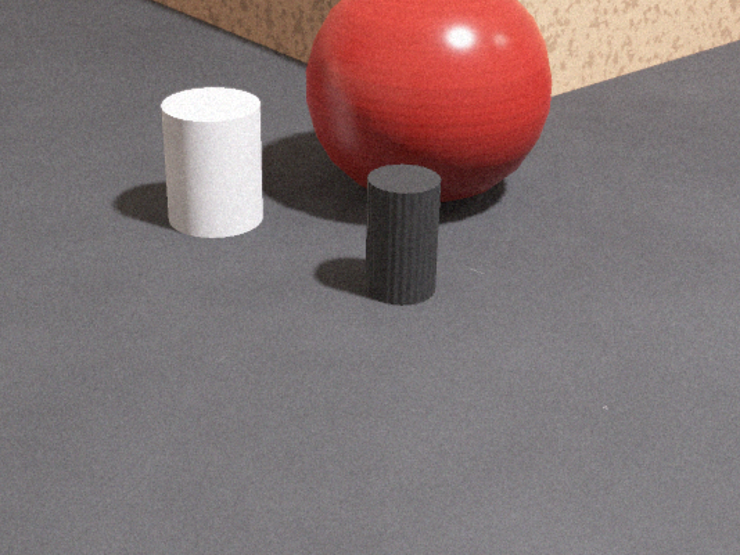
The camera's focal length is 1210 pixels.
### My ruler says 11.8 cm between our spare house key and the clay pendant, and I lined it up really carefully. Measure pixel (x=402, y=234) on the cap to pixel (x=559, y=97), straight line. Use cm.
16.6 cm

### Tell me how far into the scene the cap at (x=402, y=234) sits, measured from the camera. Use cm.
28.9 cm

